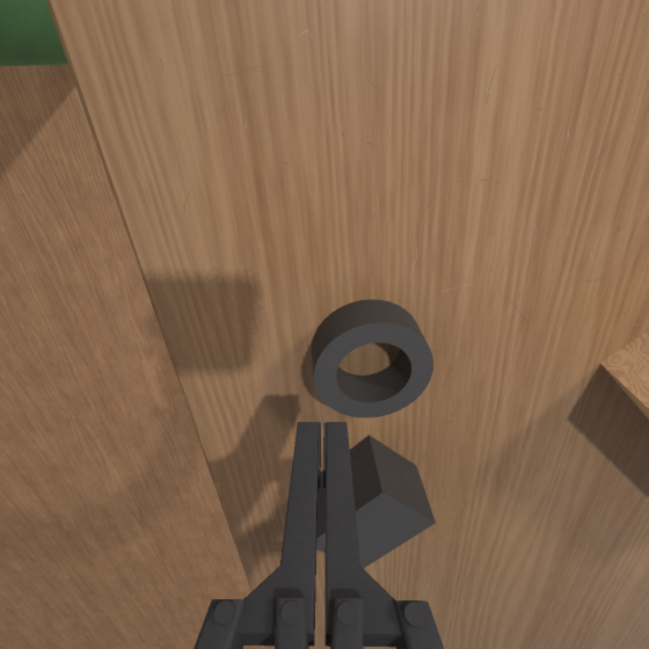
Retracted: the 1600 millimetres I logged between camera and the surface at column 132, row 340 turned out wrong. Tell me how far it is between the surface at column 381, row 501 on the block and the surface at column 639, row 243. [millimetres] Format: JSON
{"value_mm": 158}
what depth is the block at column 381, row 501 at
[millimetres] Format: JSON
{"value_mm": 197}
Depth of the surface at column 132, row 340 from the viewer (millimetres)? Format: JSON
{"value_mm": 1145}
